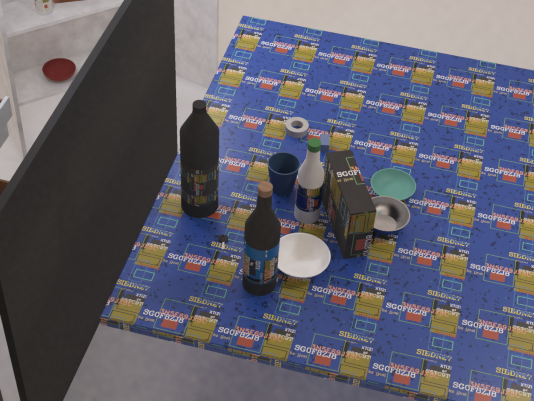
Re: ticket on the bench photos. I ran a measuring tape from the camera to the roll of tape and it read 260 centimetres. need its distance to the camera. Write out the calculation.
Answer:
Depth ≈ 260.0 cm, as given
So the depth is 260.0 cm.
